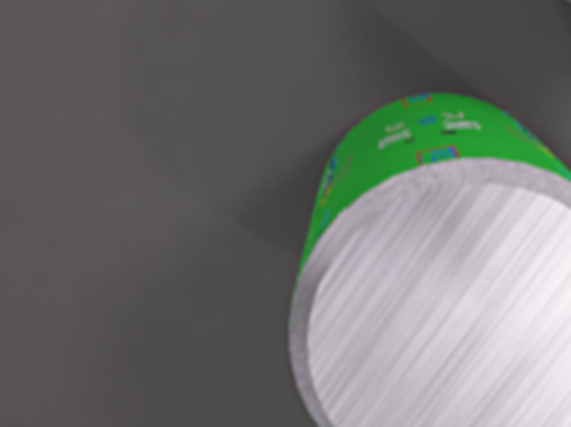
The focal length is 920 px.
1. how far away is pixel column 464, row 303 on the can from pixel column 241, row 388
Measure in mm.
about 144 millimetres
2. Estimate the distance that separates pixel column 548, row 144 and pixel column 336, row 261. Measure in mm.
about 126 millimetres
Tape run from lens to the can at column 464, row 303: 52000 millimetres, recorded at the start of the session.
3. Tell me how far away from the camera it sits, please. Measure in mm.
About 177 millimetres, going by the photo. Is 52000 millimetres a typo?
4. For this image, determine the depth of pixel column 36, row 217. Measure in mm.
about 297 millimetres
